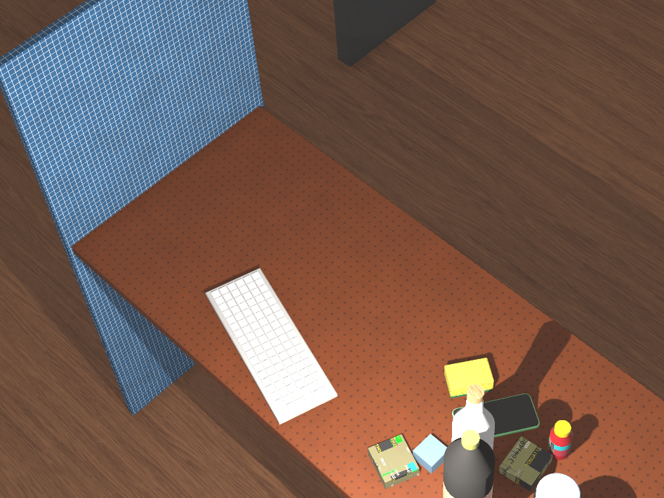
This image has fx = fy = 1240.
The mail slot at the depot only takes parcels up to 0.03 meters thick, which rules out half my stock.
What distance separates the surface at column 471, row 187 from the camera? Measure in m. Looks like 3.8 meters.
